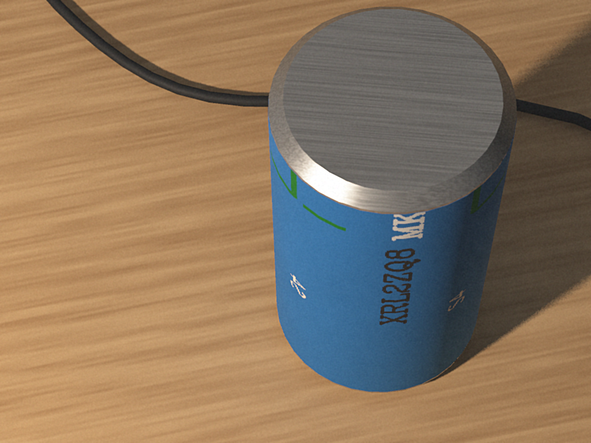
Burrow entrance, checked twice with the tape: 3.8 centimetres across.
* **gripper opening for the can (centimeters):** 6.5
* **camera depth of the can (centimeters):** 39.6
